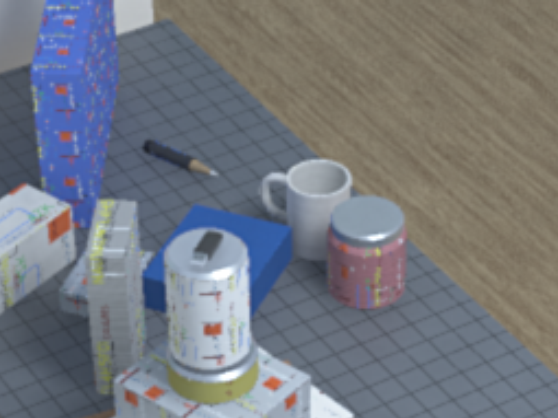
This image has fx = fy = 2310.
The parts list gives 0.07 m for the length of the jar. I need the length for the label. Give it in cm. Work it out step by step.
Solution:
Actual span ≈ 7.0 cm (your figure)
No estimate is needed, so the answer is 7.0 cm.
